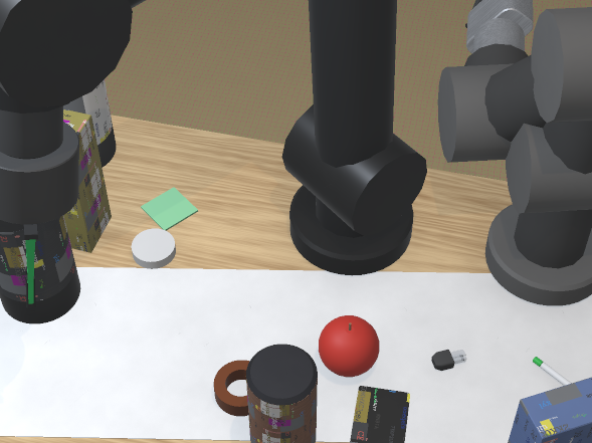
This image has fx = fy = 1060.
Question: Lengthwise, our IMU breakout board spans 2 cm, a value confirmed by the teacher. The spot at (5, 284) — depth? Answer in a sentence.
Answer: The range from the camera to the spot at (5, 284) is 111.4 cm.

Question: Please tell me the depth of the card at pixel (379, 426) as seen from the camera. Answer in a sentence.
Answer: The card at pixel (379, 426) is at a depth of 107.5 cm.

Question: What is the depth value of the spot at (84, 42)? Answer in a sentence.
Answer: Seen from the camera, the spot at (84, 42) lies at a depth of 74.4 cm.

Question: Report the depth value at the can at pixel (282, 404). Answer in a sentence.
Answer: The z-distance from the camera to the can at pixel (282, 404) is 95.7 cm.

